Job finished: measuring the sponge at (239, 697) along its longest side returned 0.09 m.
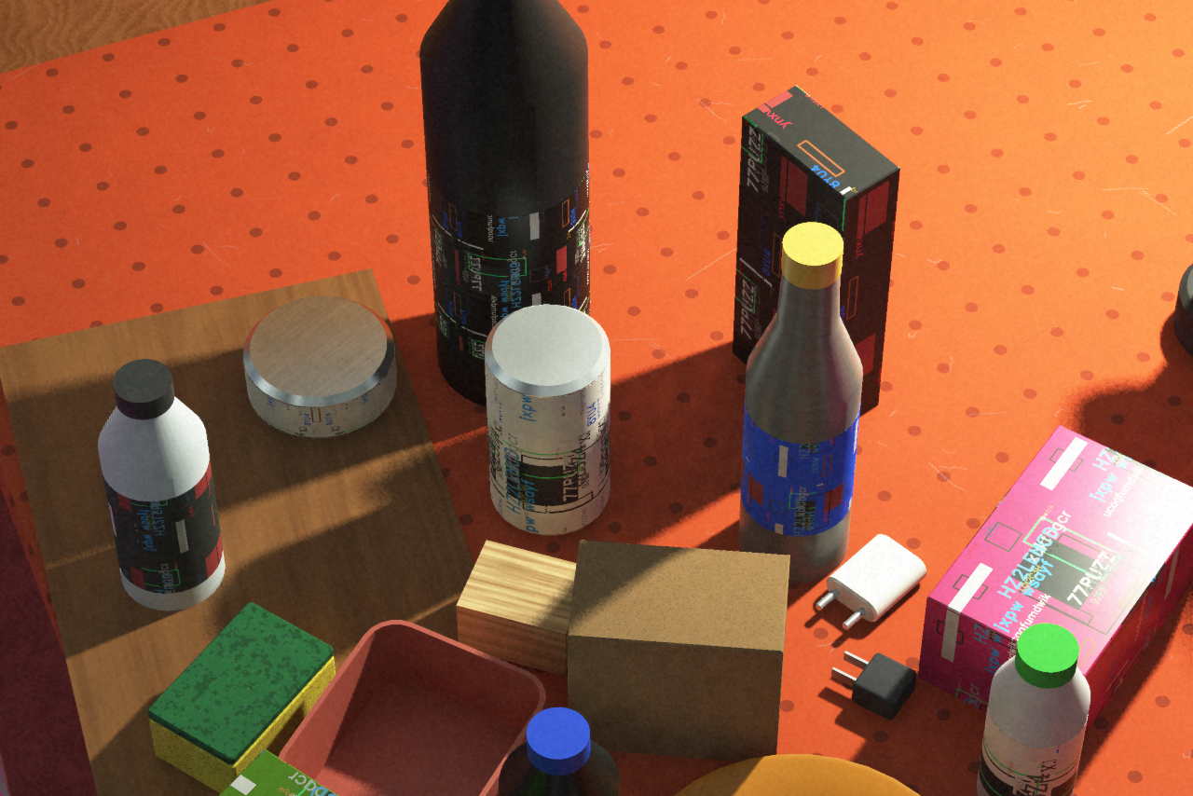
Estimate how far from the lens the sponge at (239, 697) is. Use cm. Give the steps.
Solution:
Physical span = 9.0 cm (your figure)
Edge pixels: (179, 768), (307, 633)
Span in pixels = sqrt((307 - 179)^2 + (768 - 633)^2) = 186 px
Focal length: about 3220 px
Distance = focal length * physical span / span in pixels = 3220 * 9.0 / 186 = 155.8 cm
